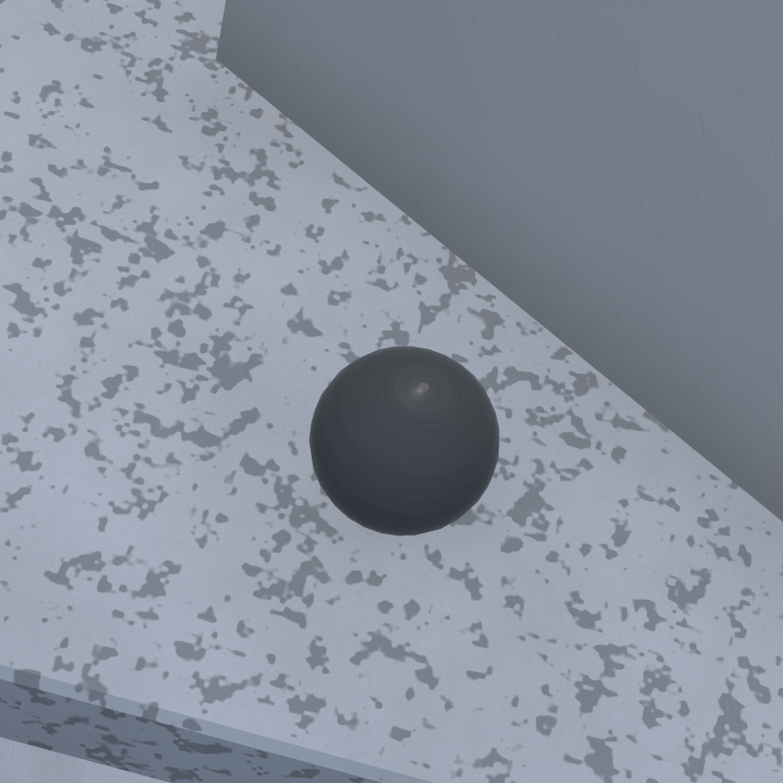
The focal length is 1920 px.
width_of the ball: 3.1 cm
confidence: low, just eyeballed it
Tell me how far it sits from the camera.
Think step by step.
True size ≈ 3.9 cm
Opposite edges: (319, 483), (488, 399)
Size in the image = √((488 - 319)² + (483 - 399)²) = 189 px
Distance = focal length × true size / size in the image = 1920 × 3.9 / 189 = 39.6 cm
